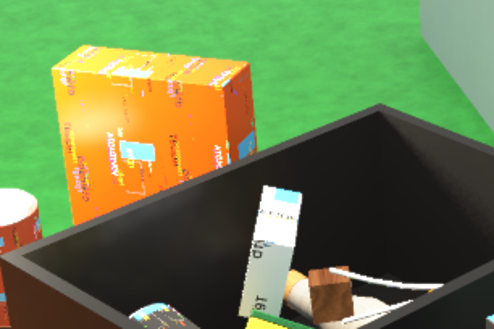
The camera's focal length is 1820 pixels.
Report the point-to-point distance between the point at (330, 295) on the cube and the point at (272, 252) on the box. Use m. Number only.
0.08
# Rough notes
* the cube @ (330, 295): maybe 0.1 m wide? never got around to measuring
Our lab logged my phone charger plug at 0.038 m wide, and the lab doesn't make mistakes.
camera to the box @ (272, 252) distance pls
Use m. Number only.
1.42
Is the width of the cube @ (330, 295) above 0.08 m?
no
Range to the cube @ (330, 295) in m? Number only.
1.48
